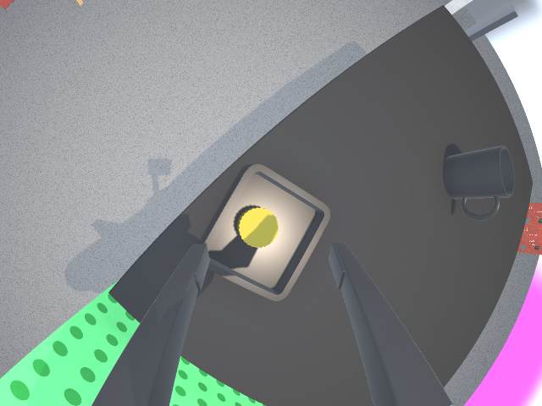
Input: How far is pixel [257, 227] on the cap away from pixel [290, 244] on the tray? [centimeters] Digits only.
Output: 5
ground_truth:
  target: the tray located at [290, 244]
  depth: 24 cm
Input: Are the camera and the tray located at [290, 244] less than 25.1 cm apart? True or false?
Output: true
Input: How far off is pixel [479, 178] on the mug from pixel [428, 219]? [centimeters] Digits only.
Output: 10.2
